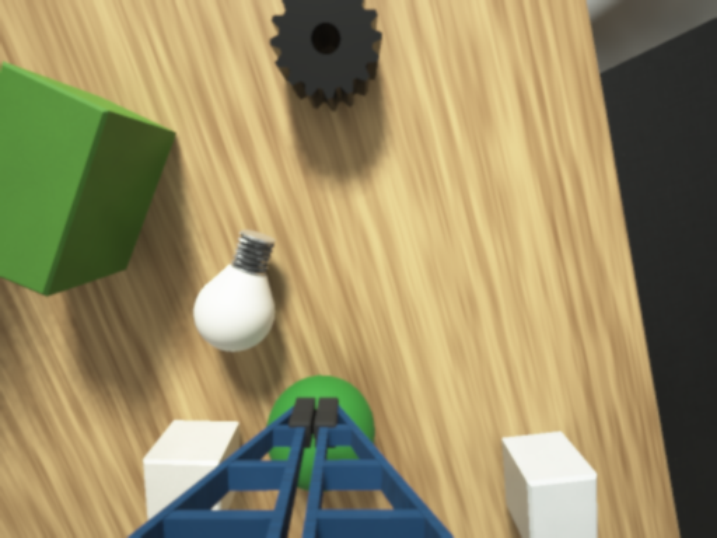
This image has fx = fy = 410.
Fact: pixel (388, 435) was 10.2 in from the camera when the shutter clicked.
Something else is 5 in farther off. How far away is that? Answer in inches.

15.2

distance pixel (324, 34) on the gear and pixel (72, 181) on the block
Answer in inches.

5.2

